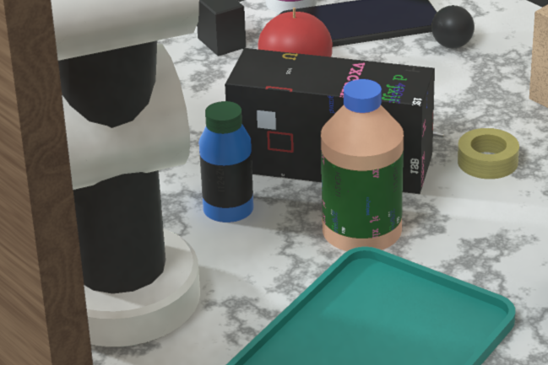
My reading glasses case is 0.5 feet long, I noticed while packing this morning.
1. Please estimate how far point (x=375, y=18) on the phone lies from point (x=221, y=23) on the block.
0.5 feet.
